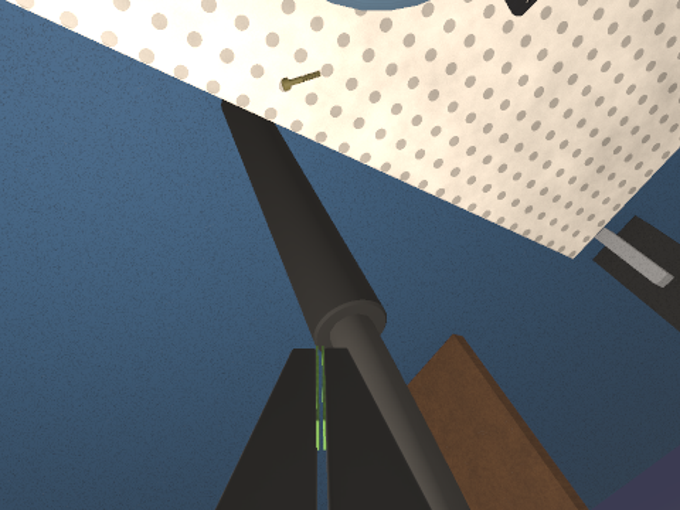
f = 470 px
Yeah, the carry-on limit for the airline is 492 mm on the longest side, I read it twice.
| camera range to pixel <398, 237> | 1497 mm |
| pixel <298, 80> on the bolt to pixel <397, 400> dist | 291 mm |
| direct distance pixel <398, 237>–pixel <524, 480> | 868 mm |
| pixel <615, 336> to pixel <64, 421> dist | 2402 mm |
